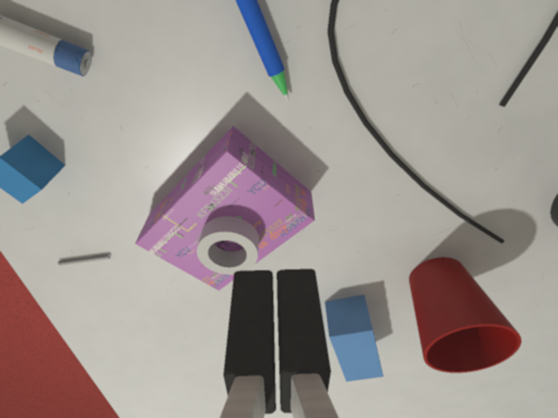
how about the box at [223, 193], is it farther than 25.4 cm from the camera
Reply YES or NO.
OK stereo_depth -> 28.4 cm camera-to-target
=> YES
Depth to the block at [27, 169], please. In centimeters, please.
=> 28.5
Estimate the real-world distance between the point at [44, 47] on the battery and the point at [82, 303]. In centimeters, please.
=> 33.6
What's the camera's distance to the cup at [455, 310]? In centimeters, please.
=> 33
